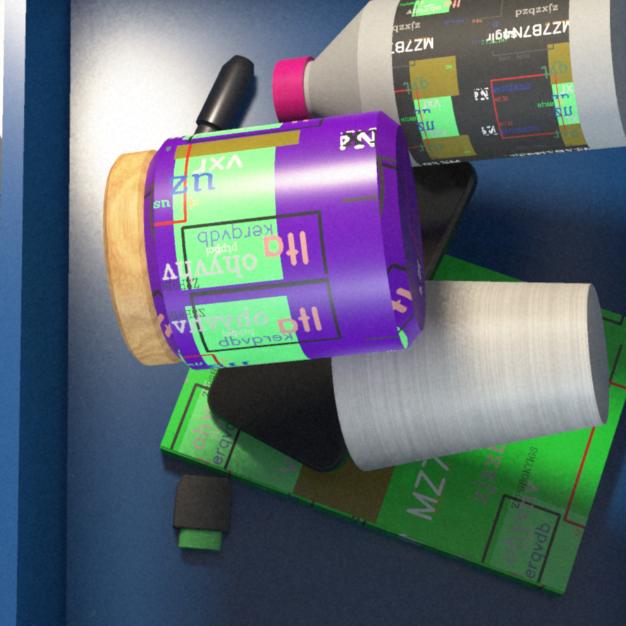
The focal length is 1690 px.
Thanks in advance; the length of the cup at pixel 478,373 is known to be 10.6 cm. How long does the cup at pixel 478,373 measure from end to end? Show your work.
True size ≈ 10.6 cm (from the question)
There's nothing to calculate: the length is 10.6 cm.
